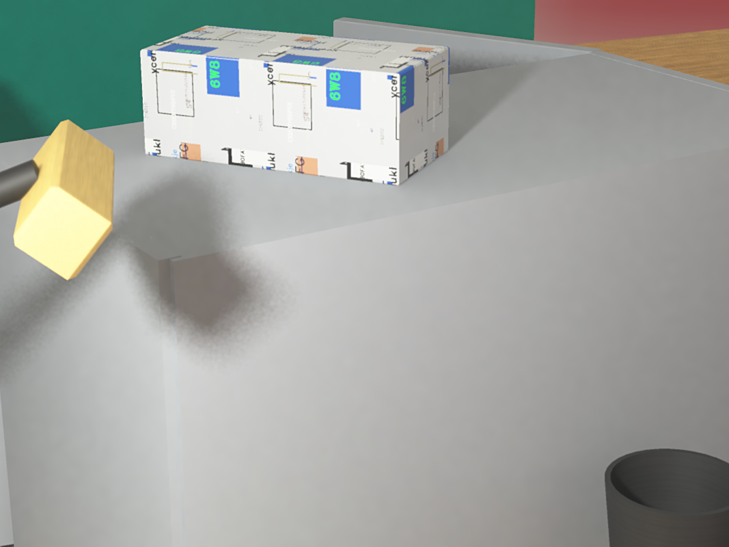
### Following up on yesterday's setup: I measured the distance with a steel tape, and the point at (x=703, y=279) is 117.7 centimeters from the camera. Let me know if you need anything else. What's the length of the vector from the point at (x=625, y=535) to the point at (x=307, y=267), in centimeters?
30.8

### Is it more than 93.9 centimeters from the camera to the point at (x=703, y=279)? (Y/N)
Y

